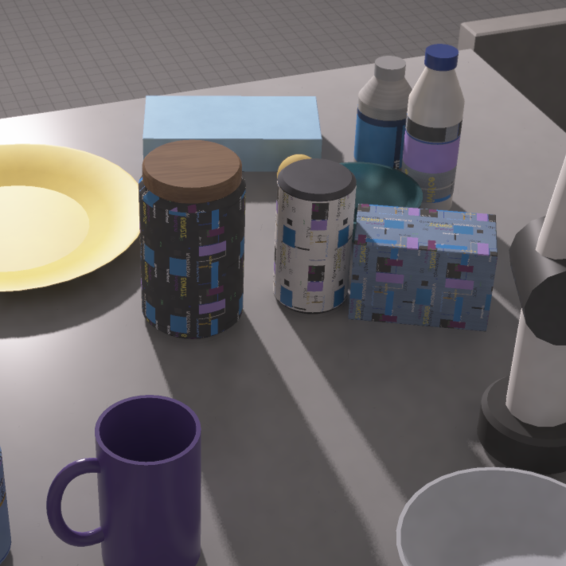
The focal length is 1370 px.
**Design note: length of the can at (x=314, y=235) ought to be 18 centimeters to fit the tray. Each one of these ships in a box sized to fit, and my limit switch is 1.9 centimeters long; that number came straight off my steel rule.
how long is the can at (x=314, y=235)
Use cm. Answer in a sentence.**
The true length of the can at (x=314, y=235), not its pixel size, is 13.4 cm.

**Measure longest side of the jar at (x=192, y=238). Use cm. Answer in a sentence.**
The longest visible dimension of the jar at (x=192, y=238) is 16.5 cm.

